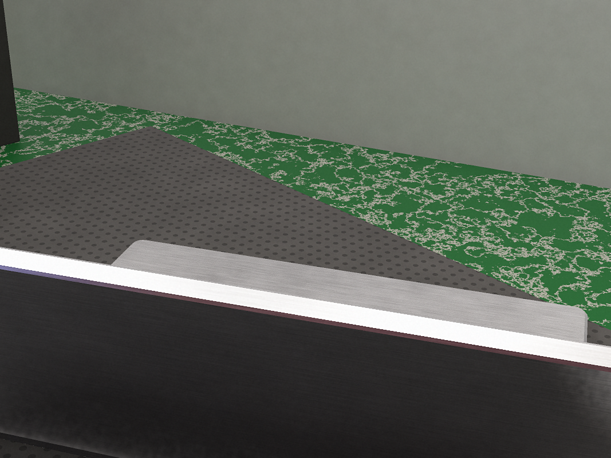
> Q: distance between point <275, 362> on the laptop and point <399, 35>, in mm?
2602 mm
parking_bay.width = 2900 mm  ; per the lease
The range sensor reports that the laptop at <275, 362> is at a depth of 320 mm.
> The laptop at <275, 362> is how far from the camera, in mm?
320 mm
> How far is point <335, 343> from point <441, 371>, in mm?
34 mm
